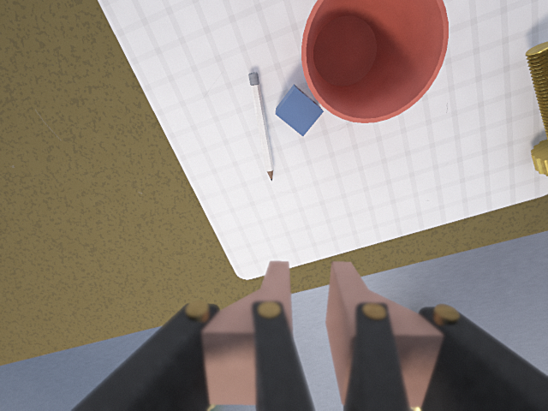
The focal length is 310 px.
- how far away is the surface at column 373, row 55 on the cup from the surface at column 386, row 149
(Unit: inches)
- The distance is about 3.5 inches.
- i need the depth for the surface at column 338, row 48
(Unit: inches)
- Roughly 10.9 inches from the viewpoint.
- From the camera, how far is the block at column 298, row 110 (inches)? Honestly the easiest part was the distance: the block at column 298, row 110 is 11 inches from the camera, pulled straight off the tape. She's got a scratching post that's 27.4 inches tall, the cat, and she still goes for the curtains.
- 11 inches, as you mentioned.
